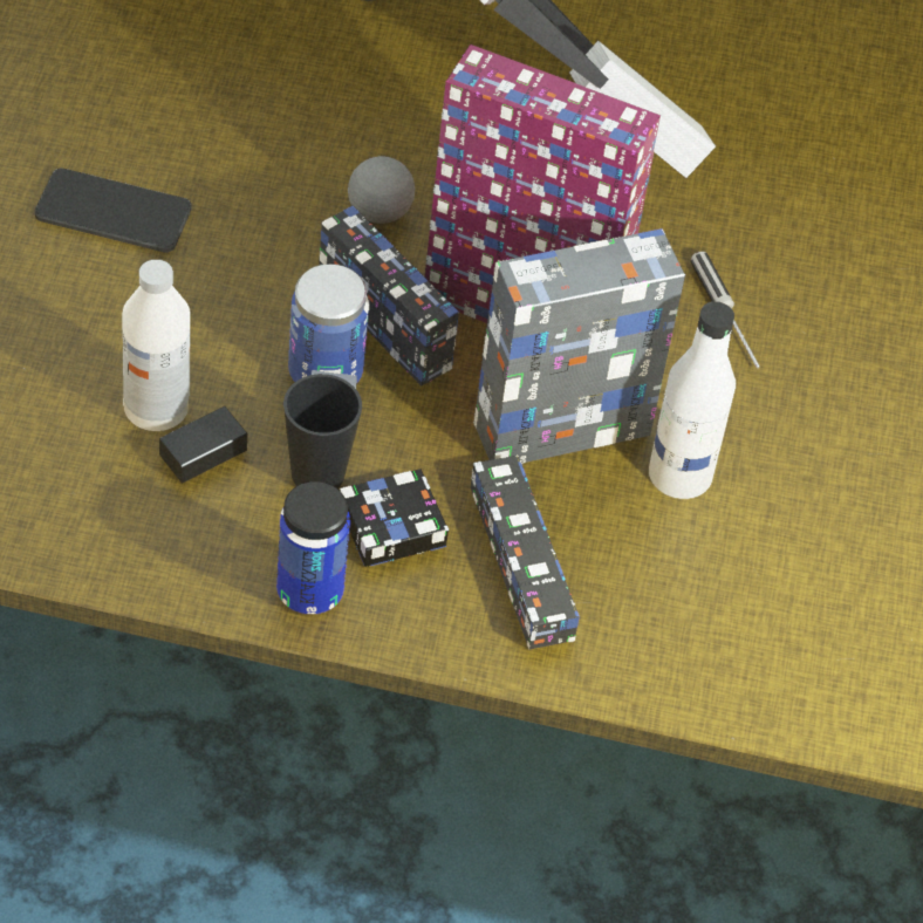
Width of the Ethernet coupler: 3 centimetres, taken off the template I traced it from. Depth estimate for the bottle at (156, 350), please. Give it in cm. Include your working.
Real span ≈ 6.0 cm
Edges: (123, 345), (189, 345)
Span in pixels = 189 - 123 = 66 px
Focal length ≈ 2950 px
Distance from the camera = focal length * real span / span in pixels = 2950 * 6.0 / 66 = 268.2 cm
